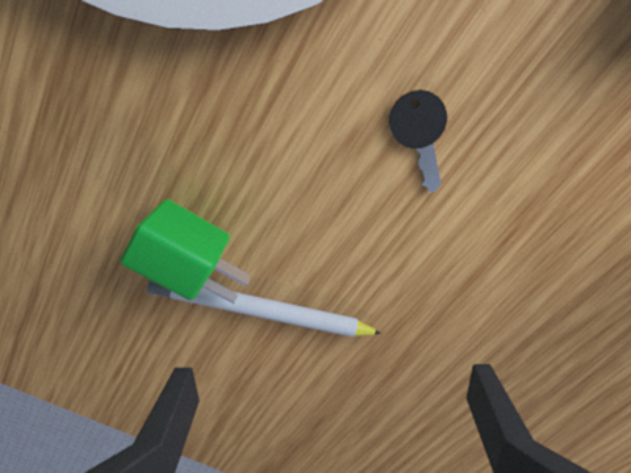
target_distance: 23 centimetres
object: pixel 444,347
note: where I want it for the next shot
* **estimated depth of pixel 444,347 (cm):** 24
